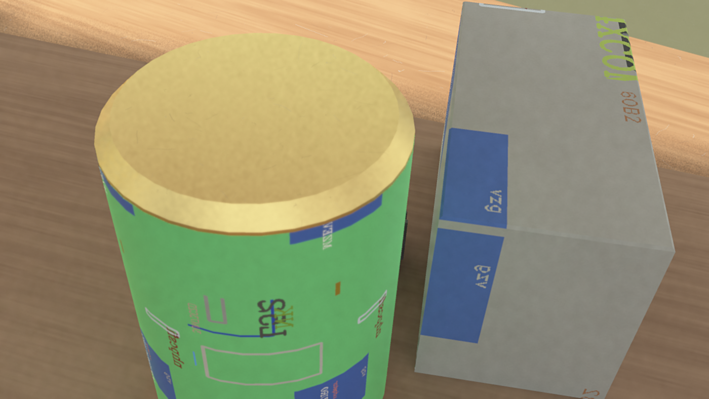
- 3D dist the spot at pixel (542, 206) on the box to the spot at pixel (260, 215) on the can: 91 mm
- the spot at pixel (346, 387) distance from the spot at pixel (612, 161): 102 mm
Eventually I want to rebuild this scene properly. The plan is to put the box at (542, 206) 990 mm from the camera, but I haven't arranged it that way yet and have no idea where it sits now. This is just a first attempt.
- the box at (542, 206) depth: 205 mm
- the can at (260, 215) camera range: 148 mm
